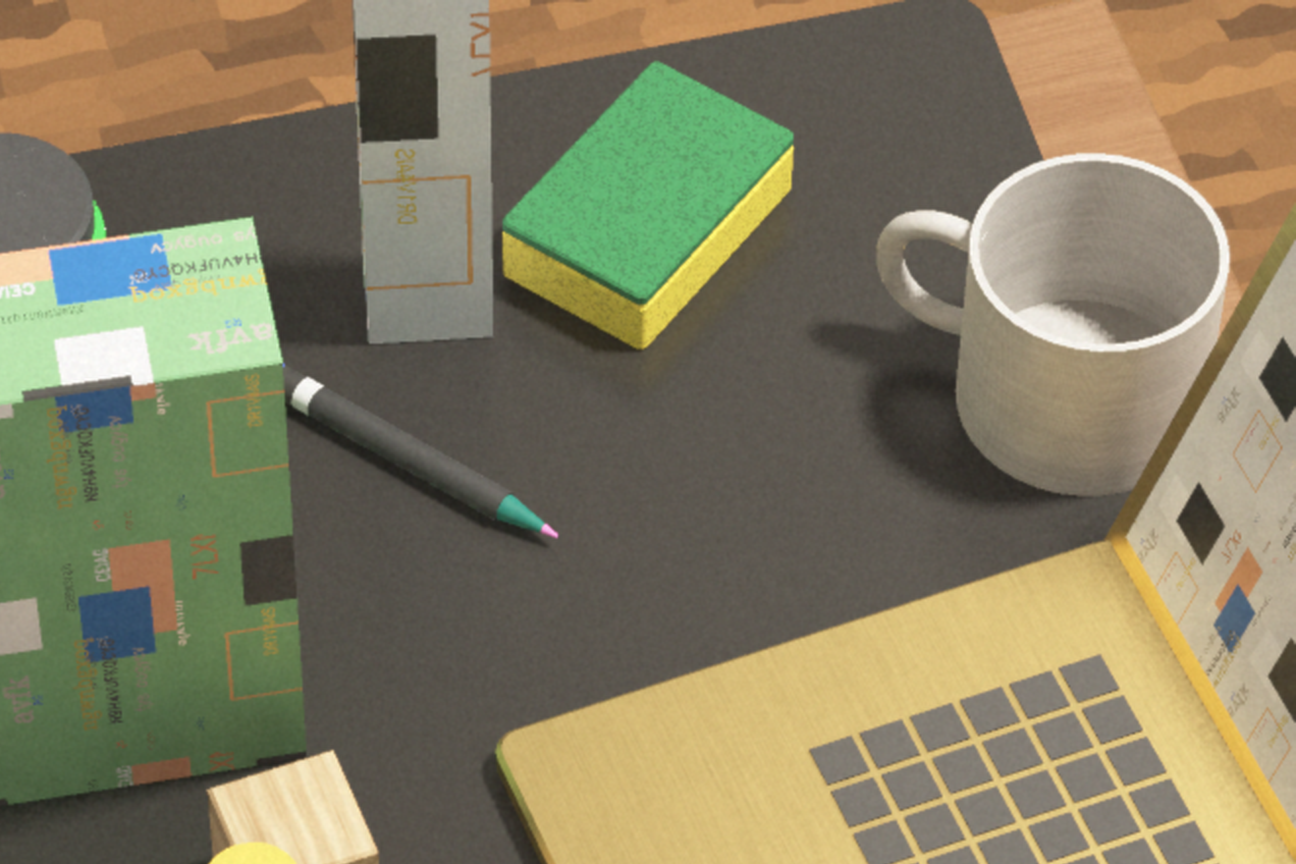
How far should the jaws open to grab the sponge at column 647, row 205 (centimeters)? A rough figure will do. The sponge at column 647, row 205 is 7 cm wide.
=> 7 cm
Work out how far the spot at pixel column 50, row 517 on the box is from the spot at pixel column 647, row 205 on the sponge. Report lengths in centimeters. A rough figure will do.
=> About 33 cm
